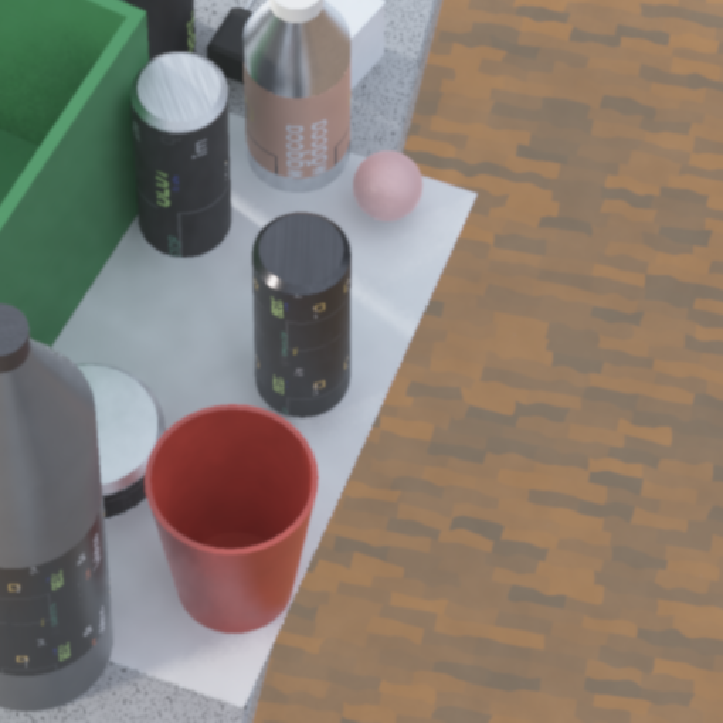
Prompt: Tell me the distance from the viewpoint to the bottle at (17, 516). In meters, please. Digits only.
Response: 2.33

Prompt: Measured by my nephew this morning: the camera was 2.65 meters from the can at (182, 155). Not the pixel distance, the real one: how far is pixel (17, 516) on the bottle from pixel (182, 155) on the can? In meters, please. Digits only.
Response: 0.32

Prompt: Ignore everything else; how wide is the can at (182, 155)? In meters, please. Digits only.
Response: 0.05

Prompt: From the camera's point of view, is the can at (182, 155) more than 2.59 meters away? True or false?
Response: True

